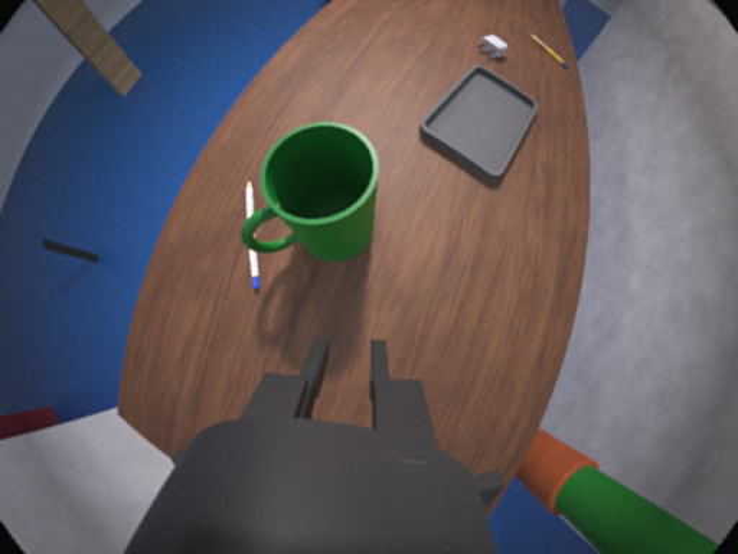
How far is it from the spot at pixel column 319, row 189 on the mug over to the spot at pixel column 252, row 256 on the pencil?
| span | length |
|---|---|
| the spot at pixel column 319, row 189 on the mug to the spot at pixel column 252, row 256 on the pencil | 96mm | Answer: 96mm
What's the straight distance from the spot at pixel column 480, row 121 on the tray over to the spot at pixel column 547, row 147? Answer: approx. 106mm
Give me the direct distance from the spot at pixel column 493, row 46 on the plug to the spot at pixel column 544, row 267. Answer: approx. 363mm
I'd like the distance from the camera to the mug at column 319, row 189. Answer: approx. 262mm
